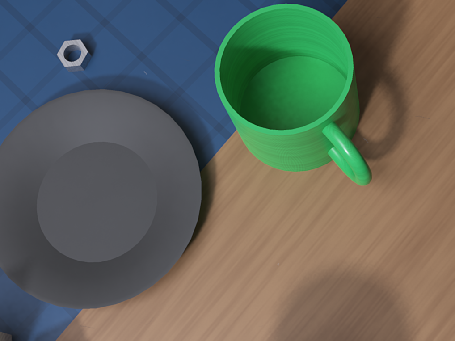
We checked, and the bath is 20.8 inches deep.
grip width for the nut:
0.8 inches
